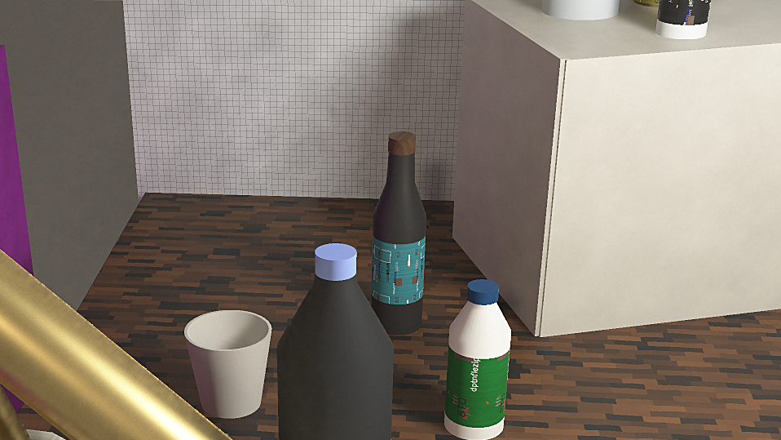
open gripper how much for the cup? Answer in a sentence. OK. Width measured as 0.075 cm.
I think there's been a mix-up: it looks like 0.075 m, not 0.075 cm.
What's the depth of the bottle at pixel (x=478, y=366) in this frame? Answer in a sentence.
It's roughly 1.189 m from the lens.
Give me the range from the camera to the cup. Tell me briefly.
1.238 m or so.
